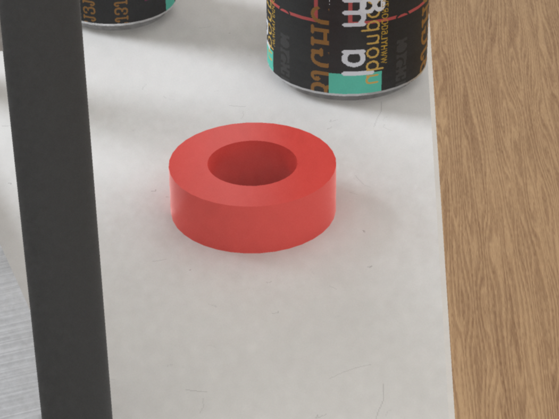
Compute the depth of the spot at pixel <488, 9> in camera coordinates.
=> Around 252.2 centimetres.
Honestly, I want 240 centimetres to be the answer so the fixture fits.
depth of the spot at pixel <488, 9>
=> Around 252.2 centimetres.
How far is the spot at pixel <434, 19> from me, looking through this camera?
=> Around 249.3 centimetres.
